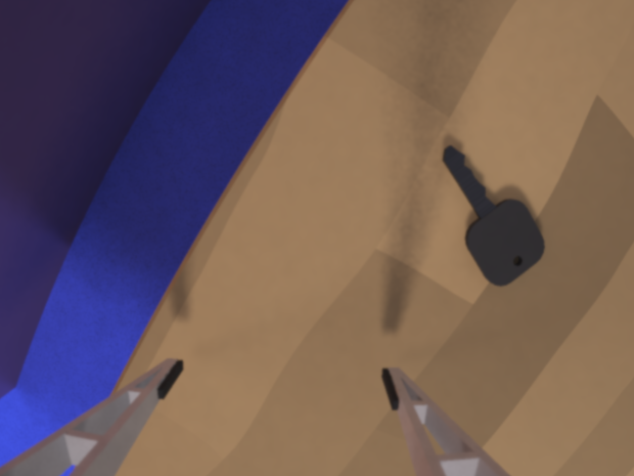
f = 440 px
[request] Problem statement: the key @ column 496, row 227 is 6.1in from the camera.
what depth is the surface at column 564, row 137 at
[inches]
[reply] Depth: 6in.
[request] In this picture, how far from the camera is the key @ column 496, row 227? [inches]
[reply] From what you told me, 6.1in.
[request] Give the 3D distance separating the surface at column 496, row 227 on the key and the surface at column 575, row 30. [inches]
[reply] Straight line: 3.6in.
